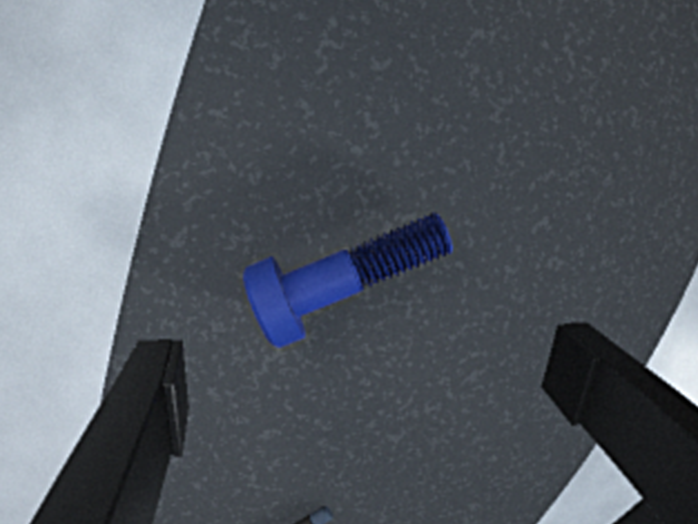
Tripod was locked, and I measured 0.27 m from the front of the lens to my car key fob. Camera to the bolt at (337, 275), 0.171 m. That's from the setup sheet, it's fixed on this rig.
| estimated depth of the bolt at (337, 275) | 0.171 m |
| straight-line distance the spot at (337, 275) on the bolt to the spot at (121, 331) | 0.088 m |
